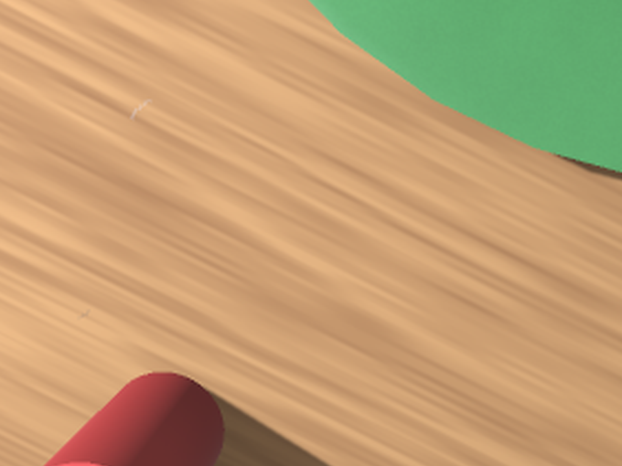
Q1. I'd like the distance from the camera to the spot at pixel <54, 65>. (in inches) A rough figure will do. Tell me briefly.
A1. Close to 8 inches.

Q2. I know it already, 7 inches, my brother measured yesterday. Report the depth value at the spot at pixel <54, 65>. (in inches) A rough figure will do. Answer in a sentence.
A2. The camera is 7 inches from the spot at pixel <54, 65>.

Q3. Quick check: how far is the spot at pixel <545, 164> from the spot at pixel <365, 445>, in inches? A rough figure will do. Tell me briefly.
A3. Straight line: 3 inches.

